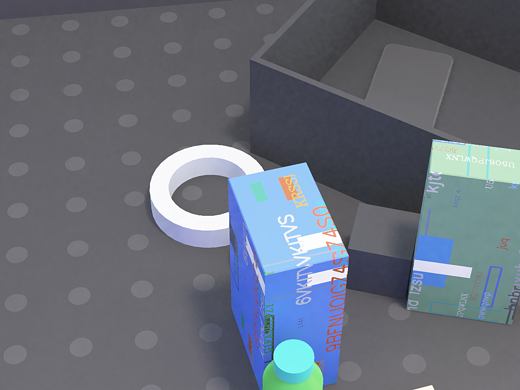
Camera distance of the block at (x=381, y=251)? Depth: 918 millimeters.
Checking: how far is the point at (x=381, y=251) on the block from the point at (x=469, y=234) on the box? Somewhere around 87 millimeters.
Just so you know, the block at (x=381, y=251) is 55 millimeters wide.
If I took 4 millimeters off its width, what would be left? Going by the figure you gave, it's 51 millimeters.
